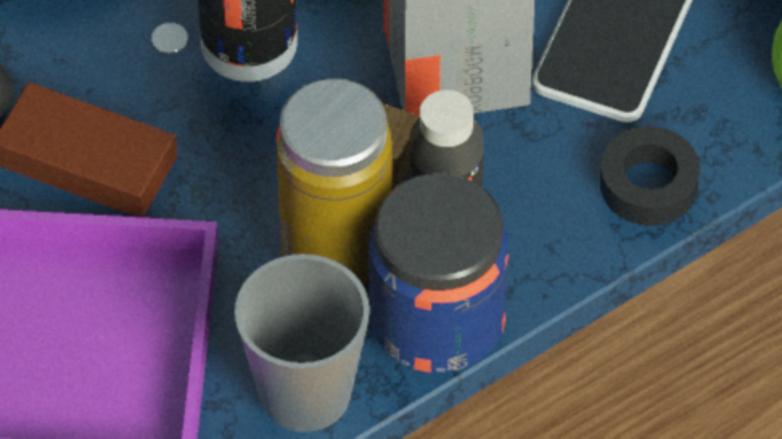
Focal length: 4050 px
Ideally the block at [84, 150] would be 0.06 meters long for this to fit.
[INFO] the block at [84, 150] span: 0.1 meters.
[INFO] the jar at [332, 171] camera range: 2.22 meters.
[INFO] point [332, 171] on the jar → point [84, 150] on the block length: 0.2 meters.
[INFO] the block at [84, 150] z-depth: 2.35 meters.
